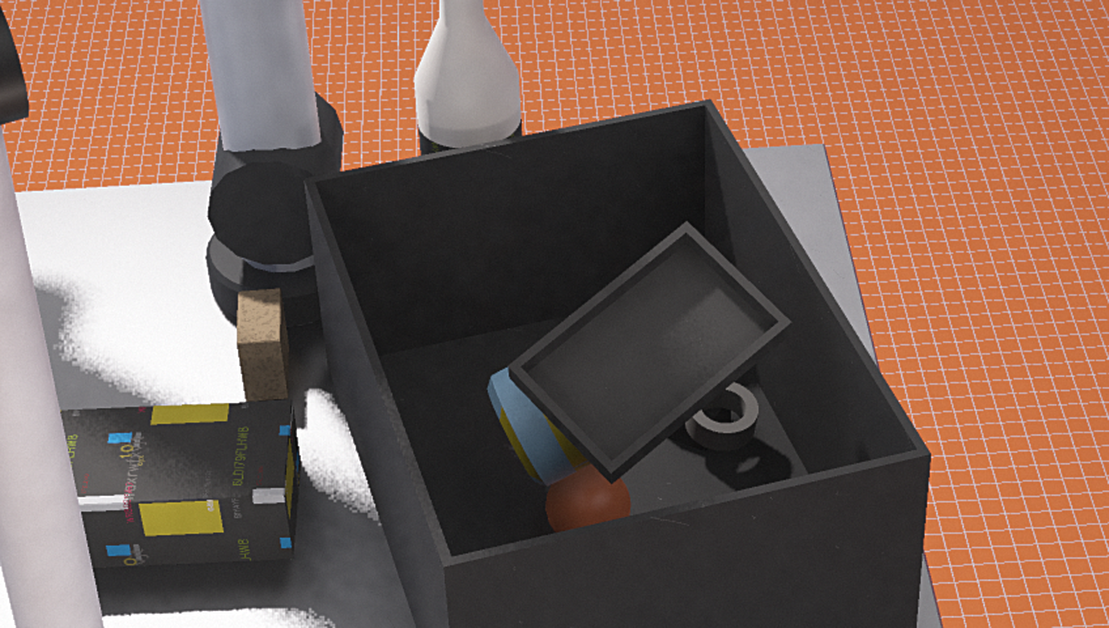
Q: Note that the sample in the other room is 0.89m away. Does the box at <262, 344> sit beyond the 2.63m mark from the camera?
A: no
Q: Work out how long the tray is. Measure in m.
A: 0.16m
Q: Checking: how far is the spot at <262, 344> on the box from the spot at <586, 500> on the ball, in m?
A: 0.29m
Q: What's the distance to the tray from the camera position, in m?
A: 1.52m
